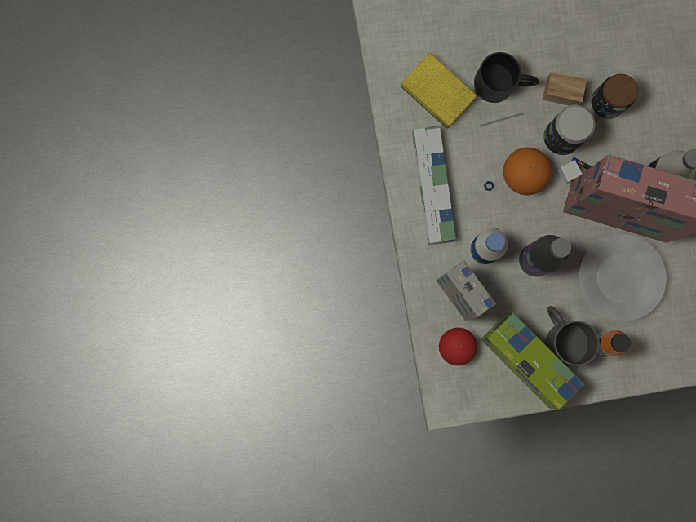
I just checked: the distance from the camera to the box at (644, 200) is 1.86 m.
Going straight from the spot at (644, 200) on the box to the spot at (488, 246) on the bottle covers 0.27 m.
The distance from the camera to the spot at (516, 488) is 2.83 m.
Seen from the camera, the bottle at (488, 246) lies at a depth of 1.99 m.
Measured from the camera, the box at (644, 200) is 1.86 m away.
